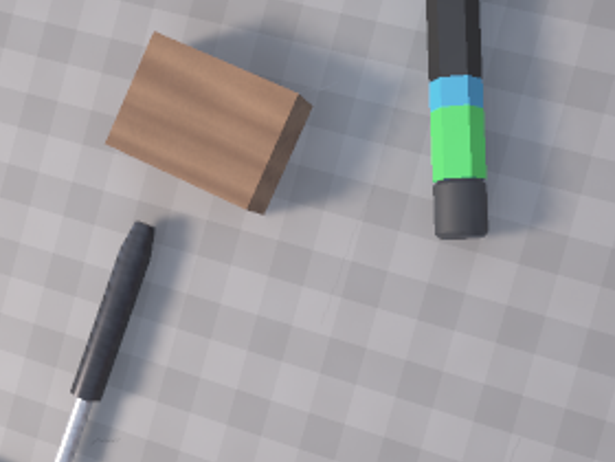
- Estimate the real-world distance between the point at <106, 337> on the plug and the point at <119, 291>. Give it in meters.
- 0.011 m
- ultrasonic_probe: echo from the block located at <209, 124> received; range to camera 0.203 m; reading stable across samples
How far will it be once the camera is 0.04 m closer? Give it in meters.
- 0.163 m
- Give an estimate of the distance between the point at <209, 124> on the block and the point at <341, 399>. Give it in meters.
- 0.065 m
